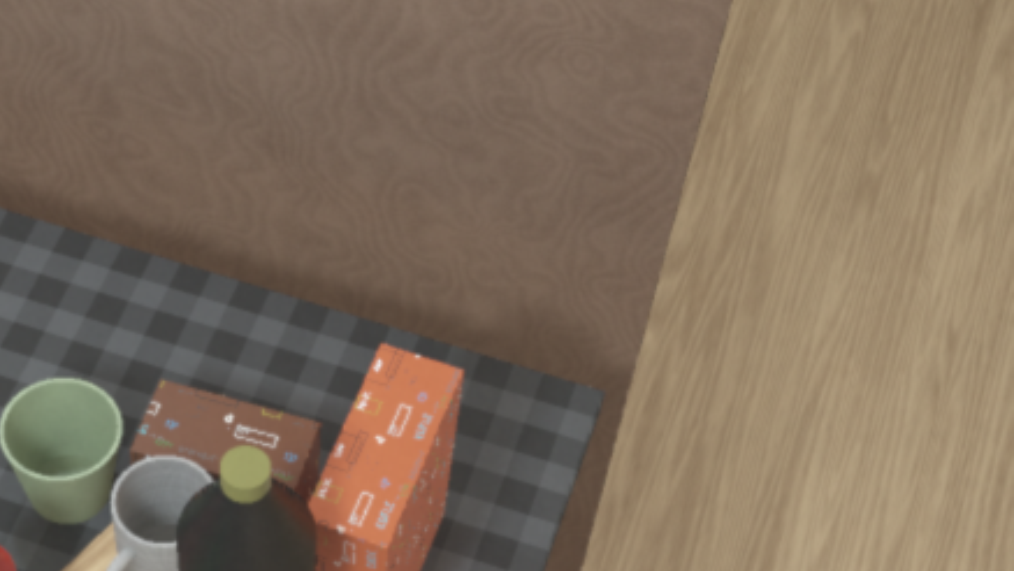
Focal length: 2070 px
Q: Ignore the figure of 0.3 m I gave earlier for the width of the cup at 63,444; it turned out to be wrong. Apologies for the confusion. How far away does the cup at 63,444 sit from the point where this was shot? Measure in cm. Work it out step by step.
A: Real span ≈ 8.4 cm
Edges: (5, 451), (117, 451)
Span in pixels = 117 − 5 = 112 px
Depth = focal length × real span / span in pixels = 2070 × 8.4 / 112 = 155.2 cm
